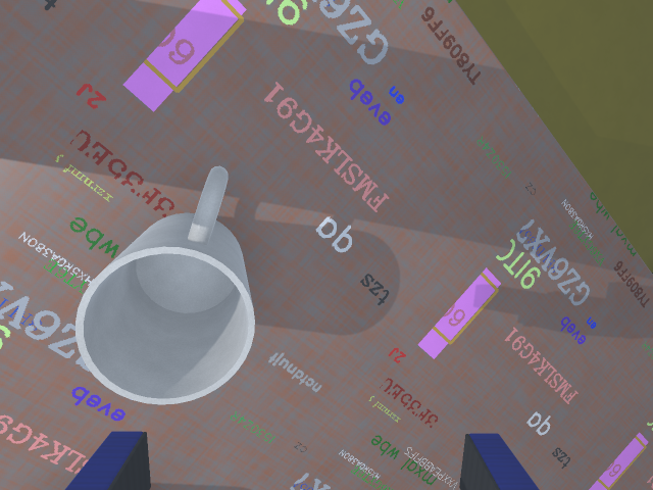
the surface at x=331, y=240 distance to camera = 302 millimeters.
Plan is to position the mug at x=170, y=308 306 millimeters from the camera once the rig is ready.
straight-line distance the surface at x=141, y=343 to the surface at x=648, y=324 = 467 millimeters.
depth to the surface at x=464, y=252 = 333 millimeters.
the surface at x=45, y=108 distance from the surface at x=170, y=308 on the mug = 146 millimeters.
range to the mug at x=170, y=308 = 279 millimeters.
